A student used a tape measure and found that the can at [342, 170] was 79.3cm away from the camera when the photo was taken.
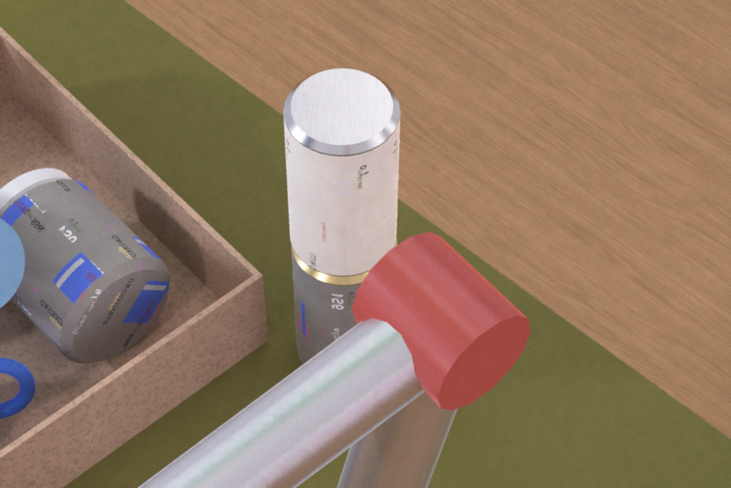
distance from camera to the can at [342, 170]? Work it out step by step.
Distance = 79.3 cm (given)
There's nothing to calculate: the depth is 79.3 cm.
